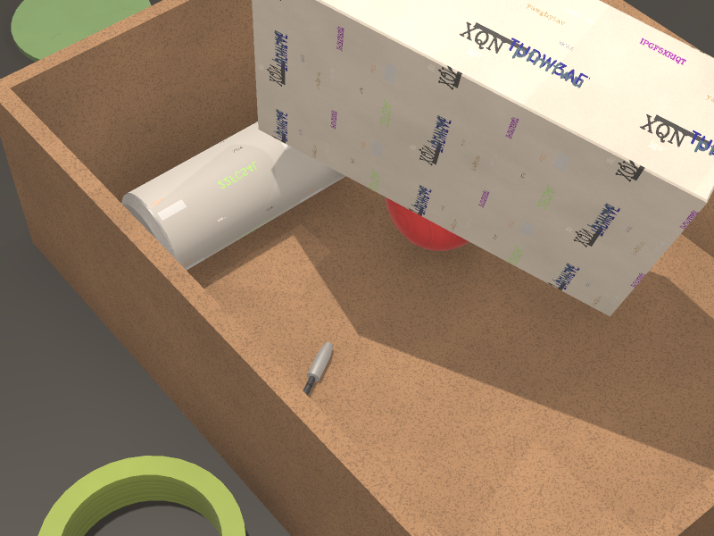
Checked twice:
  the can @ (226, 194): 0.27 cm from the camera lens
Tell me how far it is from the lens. I think there's been a mix-up: it looks like 71.6 cm, not 0.27 cm.
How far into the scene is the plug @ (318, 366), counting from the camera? 68.7 cm
